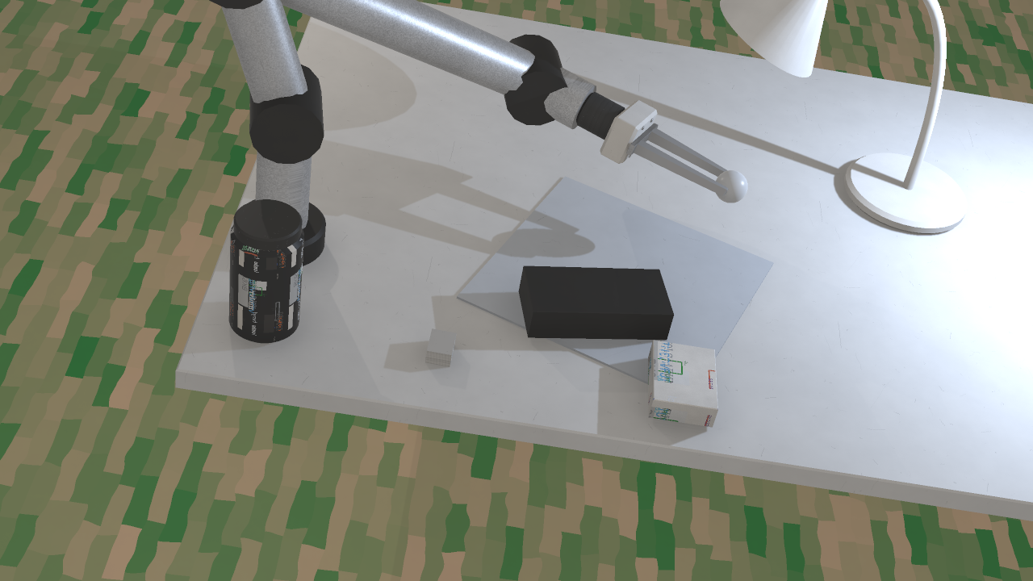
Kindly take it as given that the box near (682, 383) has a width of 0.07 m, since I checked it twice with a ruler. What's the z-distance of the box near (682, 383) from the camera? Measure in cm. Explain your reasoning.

True size ≈ 7.0 cm (as stated)
Edges: (648, 378), (716, 388)
Size in pixels = sqrt((716 - 648)^2 + (388 - 378)^2) = 69 px
Focal length ≈ 1410 px
Distance from the camera = focal length * true size / size in pixels = 1410 * 7.0 / 69 = 143.0 cm
